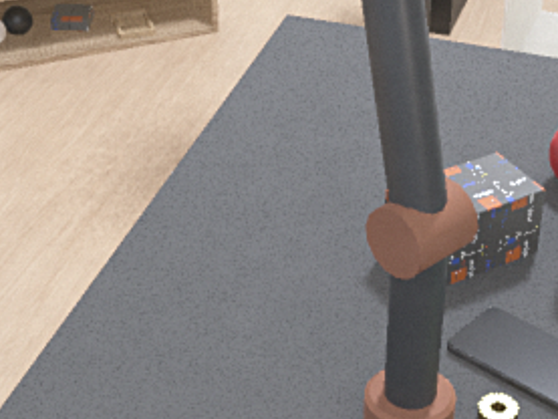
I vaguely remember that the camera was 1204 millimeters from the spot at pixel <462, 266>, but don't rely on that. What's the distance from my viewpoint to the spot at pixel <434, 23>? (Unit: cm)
Roughly 316.2 cm
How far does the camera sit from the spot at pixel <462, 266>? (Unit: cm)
Roughly 121.7 cm
